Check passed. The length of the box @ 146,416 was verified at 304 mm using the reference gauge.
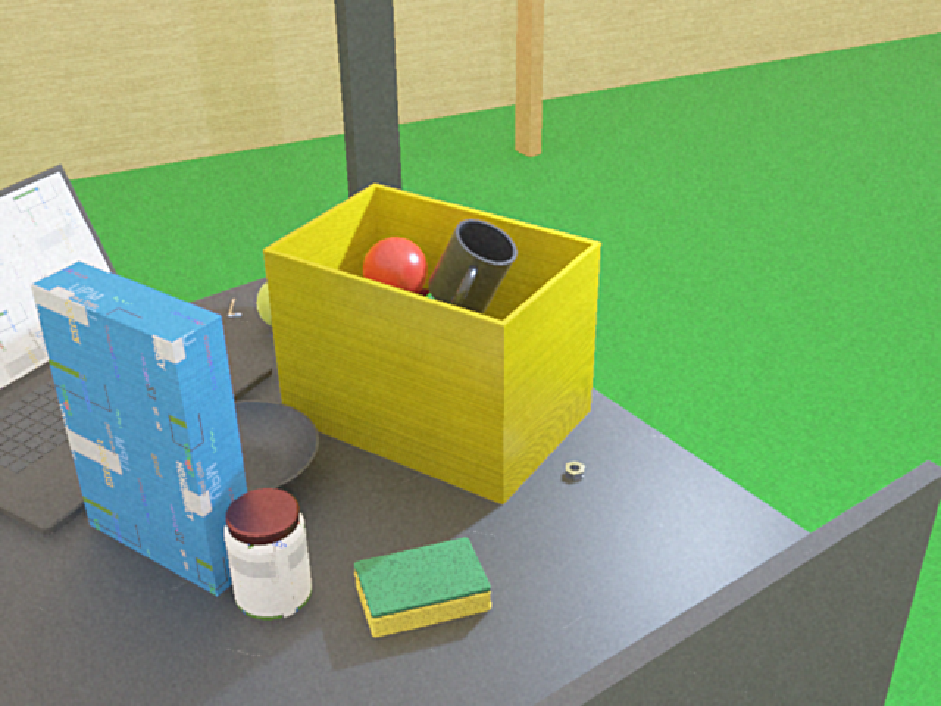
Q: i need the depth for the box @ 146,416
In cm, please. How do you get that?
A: Physical size = 30.4 cm (from the question)
Endpoints: (118, 275), (196, 583)
Size in the image = √((196 - 118)² + (583 - 275)²) = 318 px
Focal length ≈ 1130 px
Distance from the camera = focal length × physical size / size in the image = 1130 × 30.4 / 318 = 108.0 cm
